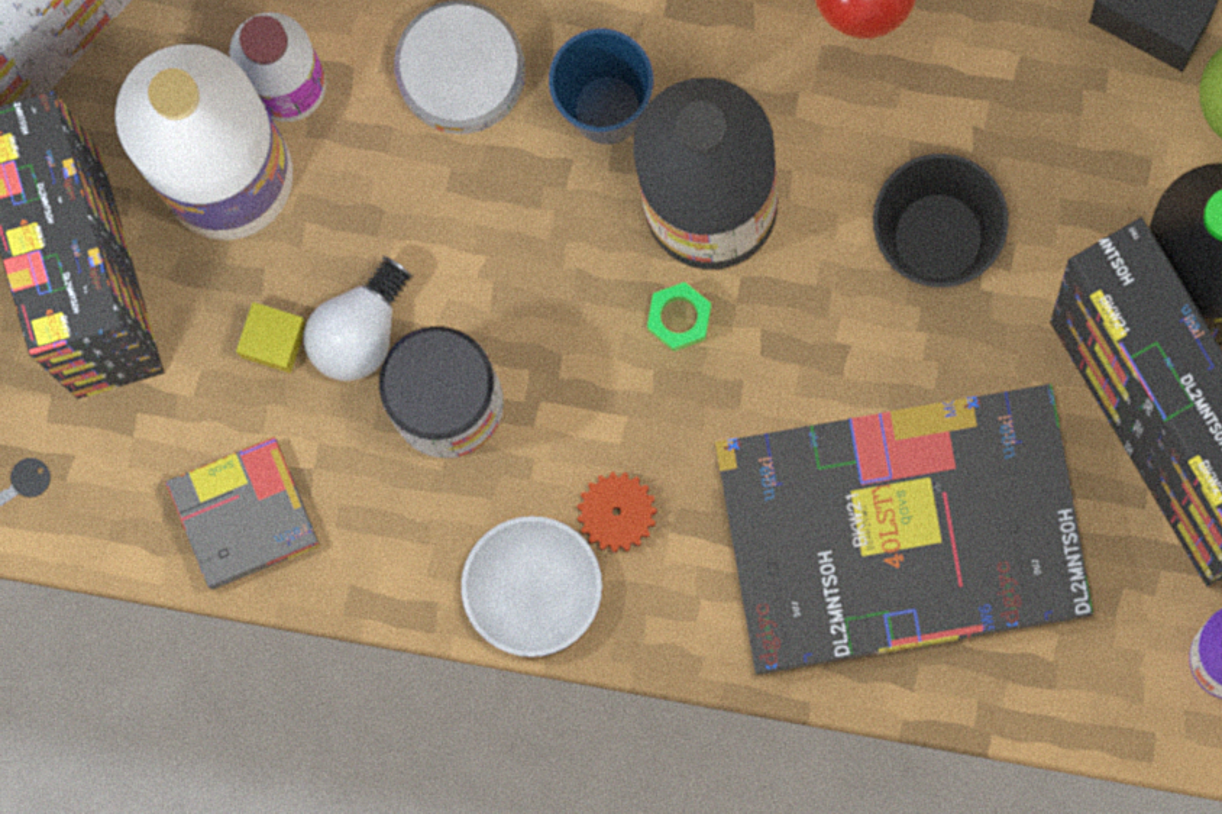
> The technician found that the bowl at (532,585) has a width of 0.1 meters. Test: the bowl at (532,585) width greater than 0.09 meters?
Yep.
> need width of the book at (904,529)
0.17 meters
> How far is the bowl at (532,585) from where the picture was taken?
The camera is 4.14 meters from the bowl at (532,585).
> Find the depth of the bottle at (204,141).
Depth: 3.89 meters.
